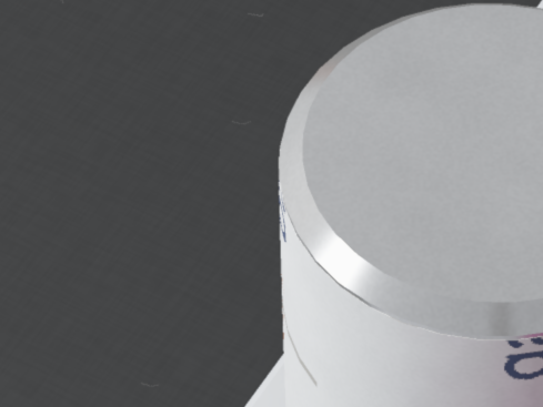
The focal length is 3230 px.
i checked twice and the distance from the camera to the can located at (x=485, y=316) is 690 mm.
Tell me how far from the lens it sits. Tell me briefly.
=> 690 mm.
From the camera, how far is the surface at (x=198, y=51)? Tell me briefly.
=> 2235 mm.
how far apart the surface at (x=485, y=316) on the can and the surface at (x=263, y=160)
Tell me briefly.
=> I get 1486 mm.
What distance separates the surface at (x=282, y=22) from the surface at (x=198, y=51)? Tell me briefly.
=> 64 mm
